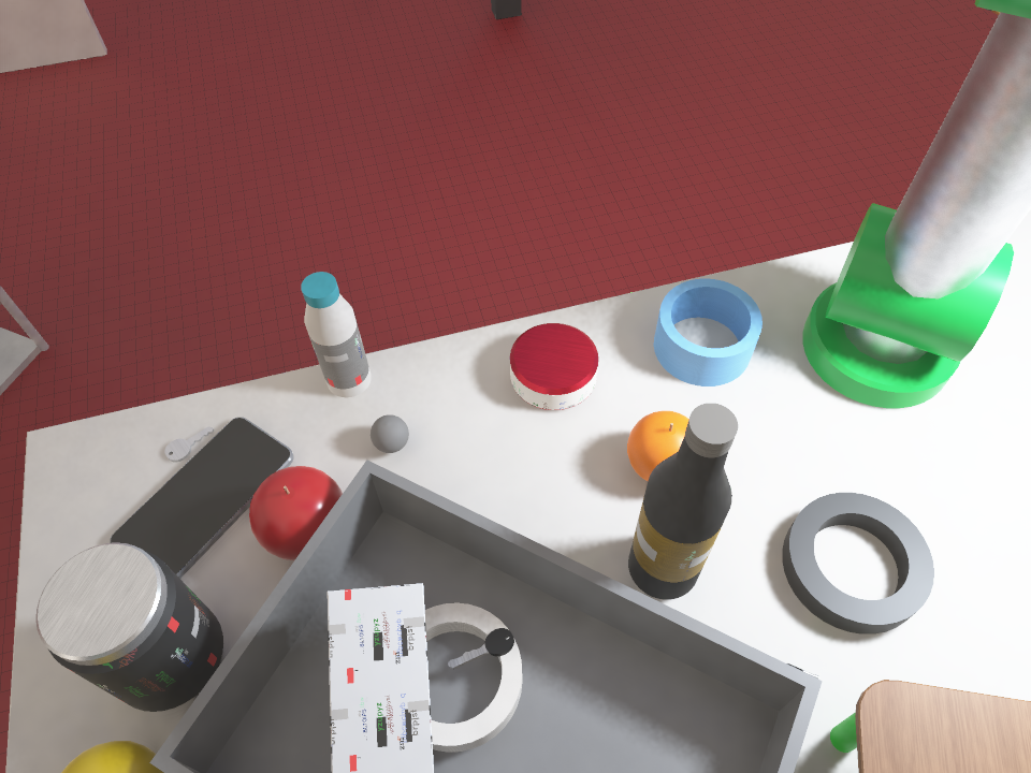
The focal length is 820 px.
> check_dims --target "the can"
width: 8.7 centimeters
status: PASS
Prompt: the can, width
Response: 8.7 centimeters wide.

